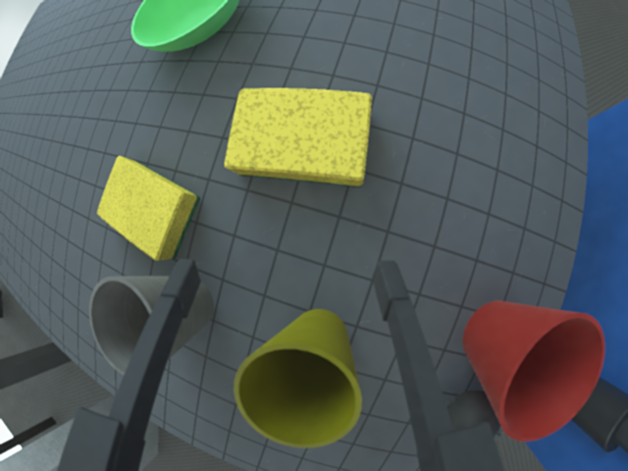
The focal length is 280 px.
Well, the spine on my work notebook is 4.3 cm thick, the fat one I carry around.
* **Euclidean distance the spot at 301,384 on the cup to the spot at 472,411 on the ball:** 14.1 cm
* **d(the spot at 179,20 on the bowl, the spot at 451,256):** 40.5 cm
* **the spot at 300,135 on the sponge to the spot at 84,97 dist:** 35.6 cm
